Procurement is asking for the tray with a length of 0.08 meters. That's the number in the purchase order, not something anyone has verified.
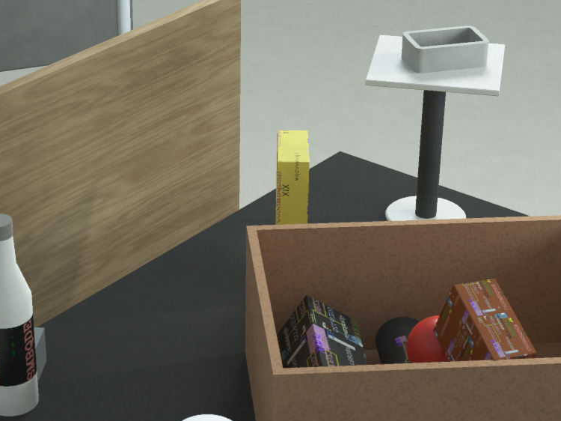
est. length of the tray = 0.11 meters
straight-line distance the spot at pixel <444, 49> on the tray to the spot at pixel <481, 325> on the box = 0.54 meters
